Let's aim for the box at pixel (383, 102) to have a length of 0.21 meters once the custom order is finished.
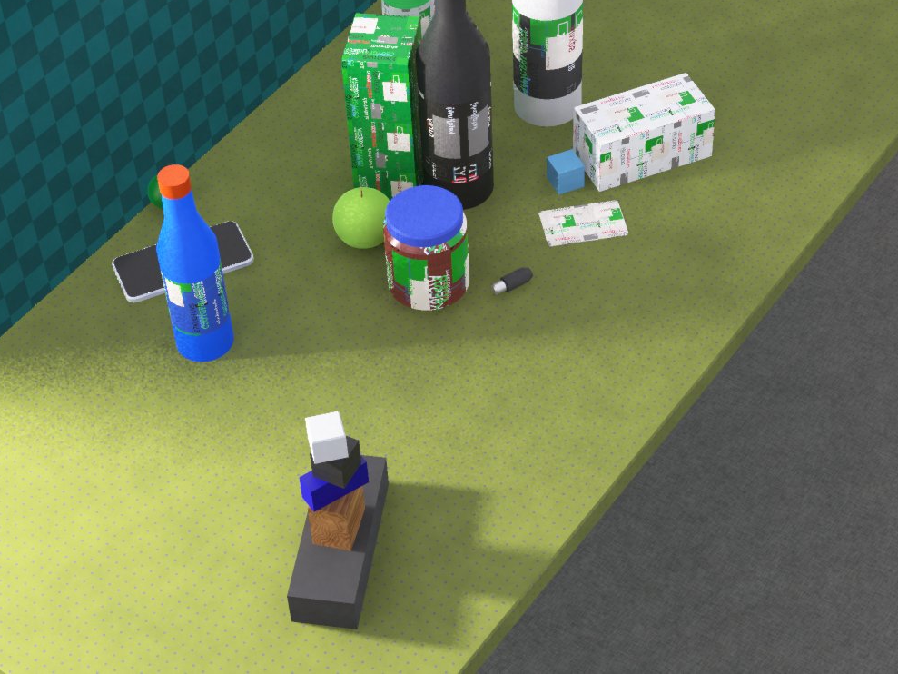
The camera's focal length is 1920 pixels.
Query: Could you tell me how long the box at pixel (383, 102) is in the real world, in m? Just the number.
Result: 0.2
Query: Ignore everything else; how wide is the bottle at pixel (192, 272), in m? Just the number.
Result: 0.06
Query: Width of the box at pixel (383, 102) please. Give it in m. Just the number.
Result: 0.08
